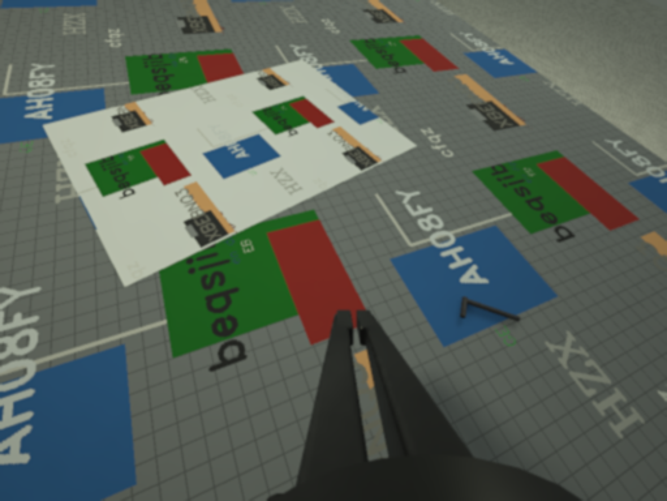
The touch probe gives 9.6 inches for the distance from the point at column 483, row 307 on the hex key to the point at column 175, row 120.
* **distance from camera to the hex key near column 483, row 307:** 6.8 inches
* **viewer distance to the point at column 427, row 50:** 14.2 inches
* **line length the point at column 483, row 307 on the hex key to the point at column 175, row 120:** 9.6 inches
